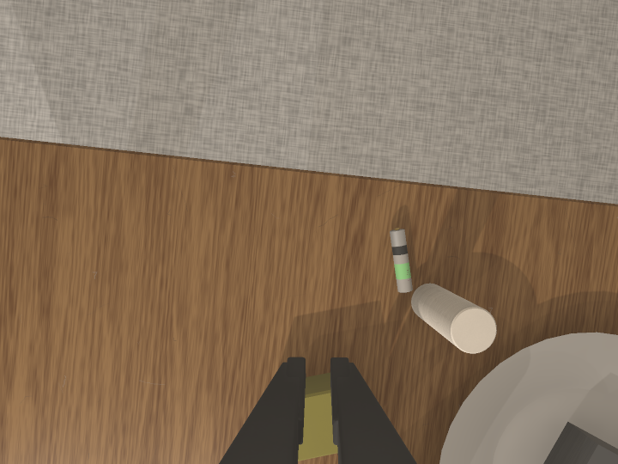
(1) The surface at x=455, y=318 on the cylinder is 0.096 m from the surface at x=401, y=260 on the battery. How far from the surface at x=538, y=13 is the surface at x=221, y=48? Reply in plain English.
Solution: 0.996 m
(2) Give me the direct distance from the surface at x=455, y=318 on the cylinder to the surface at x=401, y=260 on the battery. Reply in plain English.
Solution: From what you told me, 0.096 m.
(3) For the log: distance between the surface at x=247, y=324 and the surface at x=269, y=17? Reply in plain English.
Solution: 1.217 m
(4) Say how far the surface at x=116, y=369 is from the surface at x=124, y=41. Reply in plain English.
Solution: Straight line: 1.233 m.
